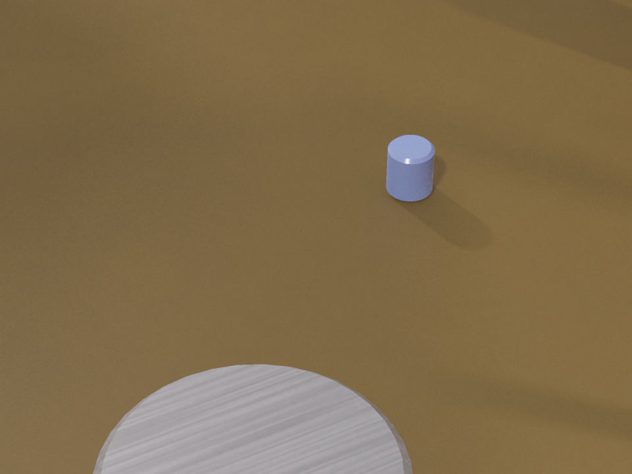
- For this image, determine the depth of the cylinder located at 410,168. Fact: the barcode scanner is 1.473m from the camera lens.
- 0.605m from the camera.
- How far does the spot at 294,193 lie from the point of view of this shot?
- I'd say 0.621m.
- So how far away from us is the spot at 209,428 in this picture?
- 0.331m or so.
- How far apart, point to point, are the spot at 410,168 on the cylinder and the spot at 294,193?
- It's about 0.049m.
